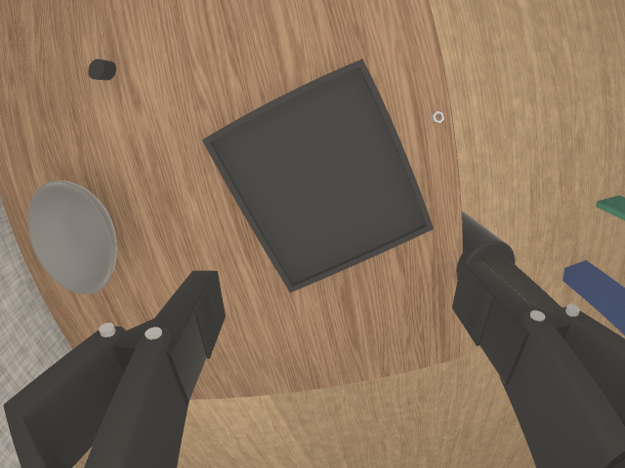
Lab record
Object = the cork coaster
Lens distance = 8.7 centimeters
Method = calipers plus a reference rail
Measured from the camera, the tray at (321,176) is 36.2 centimeters away.
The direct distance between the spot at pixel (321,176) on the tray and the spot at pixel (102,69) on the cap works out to 29.8 centimeters.
